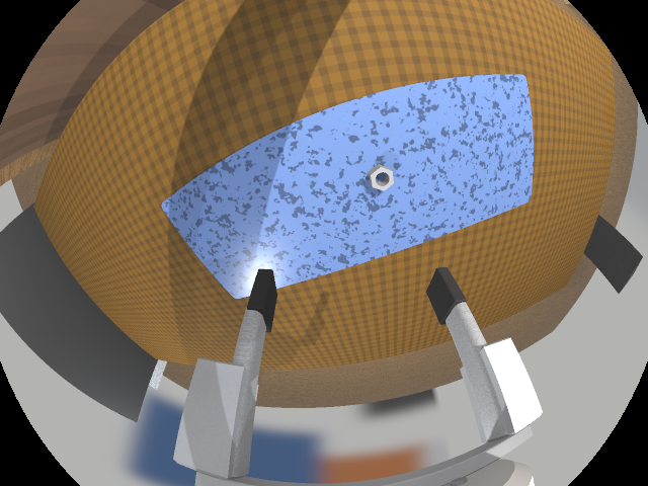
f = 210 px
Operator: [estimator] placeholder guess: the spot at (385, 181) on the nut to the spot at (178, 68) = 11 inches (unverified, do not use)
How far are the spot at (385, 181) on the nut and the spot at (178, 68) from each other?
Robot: Approx. 11.4 inches
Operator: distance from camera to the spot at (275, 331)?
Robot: Approx. 16.8 inches
